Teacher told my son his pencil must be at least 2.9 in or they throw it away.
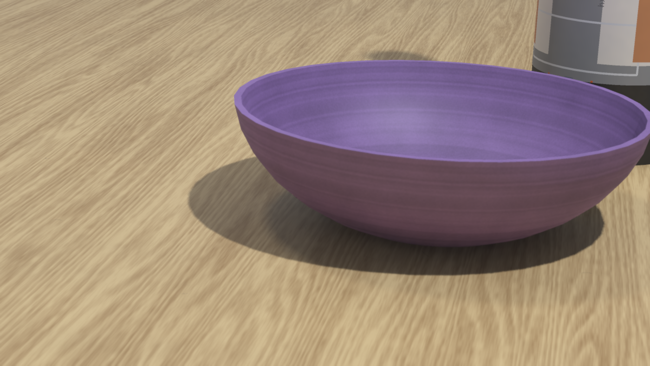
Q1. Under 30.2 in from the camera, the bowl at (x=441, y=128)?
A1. yep

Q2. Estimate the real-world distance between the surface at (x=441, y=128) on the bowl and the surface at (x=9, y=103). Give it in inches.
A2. about 9.7 in

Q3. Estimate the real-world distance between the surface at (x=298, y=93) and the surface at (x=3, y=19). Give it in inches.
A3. about 16.3 in

